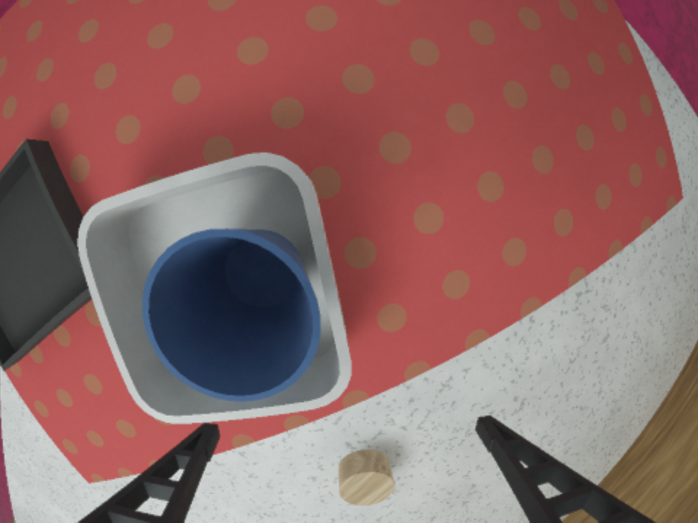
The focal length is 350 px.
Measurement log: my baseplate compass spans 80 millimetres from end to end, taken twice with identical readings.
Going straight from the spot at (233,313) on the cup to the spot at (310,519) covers 227 millimetres.
